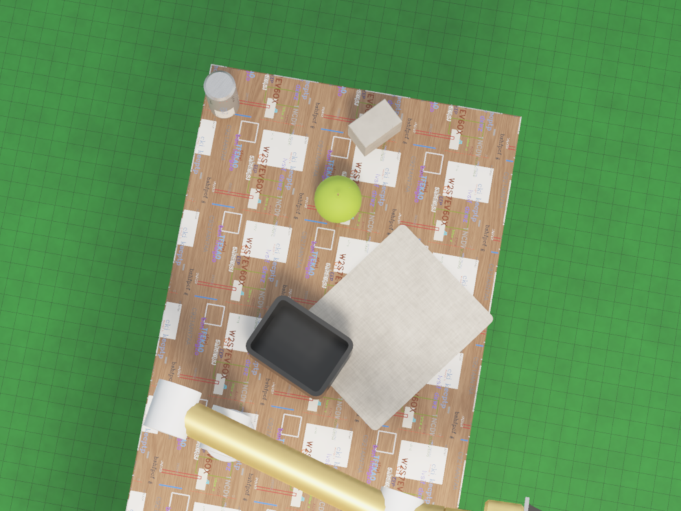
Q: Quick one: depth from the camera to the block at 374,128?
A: About 2.9 metres.
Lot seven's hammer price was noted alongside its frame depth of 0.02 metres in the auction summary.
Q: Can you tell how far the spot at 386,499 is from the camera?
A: About 2.52 metres.
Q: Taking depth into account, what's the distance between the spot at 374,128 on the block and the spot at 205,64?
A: About 0.93 metres.
